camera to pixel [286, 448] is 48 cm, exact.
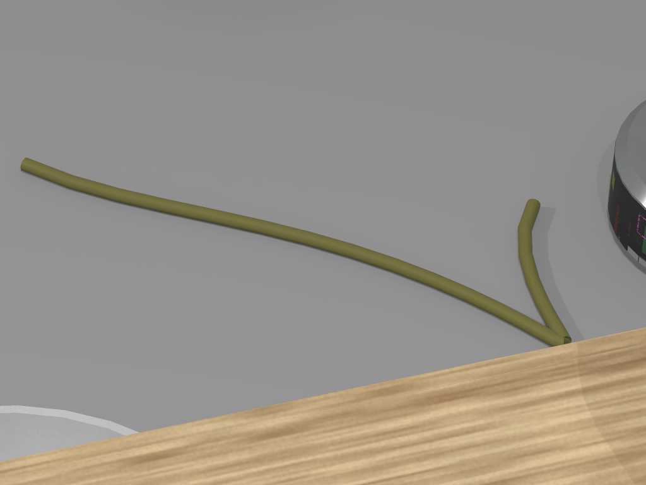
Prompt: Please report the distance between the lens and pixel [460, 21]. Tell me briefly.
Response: 103.8 cm.

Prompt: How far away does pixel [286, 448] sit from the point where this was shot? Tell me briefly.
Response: The stated value is 48 cm.

